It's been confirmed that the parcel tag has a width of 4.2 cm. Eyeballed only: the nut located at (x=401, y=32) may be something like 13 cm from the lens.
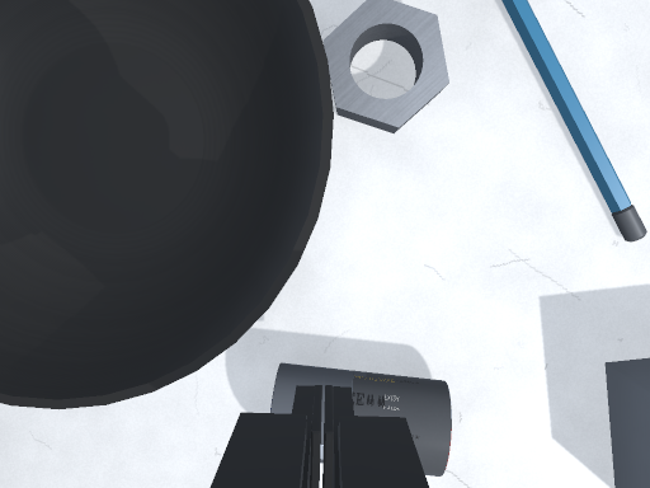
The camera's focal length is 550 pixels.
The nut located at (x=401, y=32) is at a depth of 19 cm.
